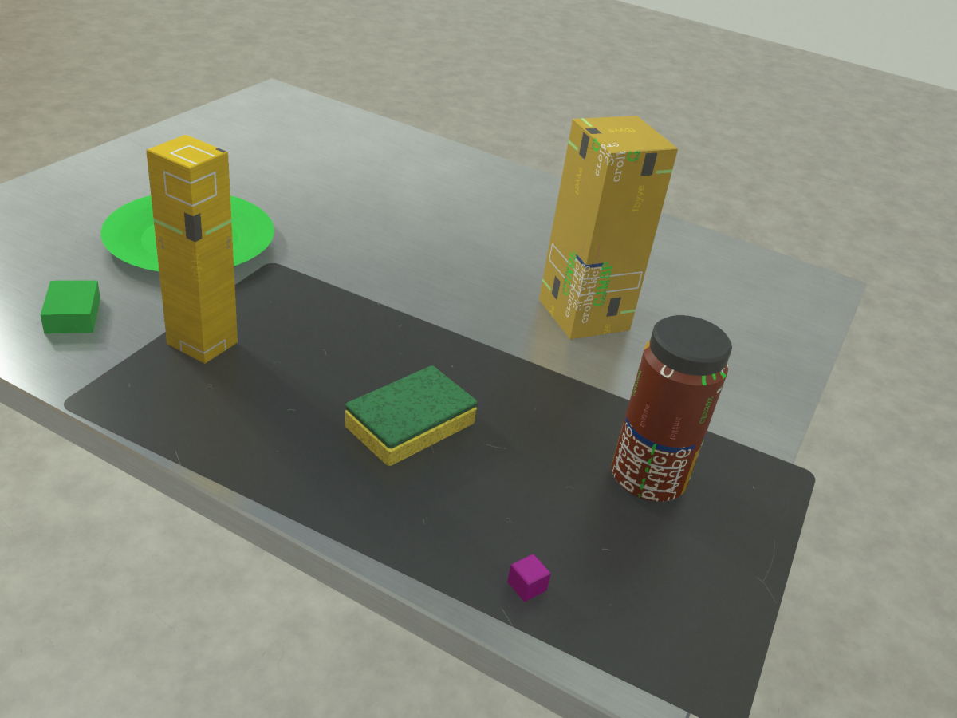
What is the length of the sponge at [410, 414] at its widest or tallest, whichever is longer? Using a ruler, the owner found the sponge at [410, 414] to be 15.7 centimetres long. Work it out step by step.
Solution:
Actual size = 15.7 cm (your figure)
There's nothing to calculate: the length is 15.7 cm.
